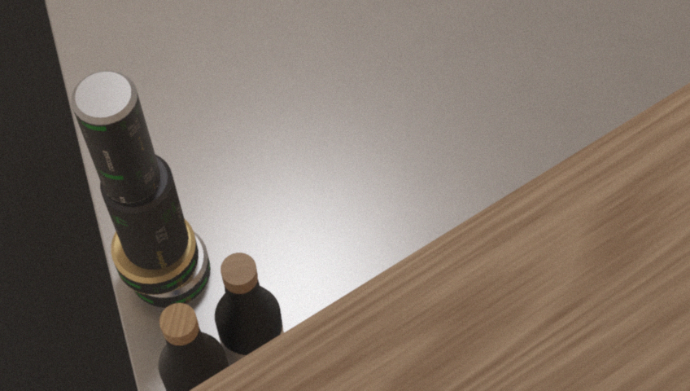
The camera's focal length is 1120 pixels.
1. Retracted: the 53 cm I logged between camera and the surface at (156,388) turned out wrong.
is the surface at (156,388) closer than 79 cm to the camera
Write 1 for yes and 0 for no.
0
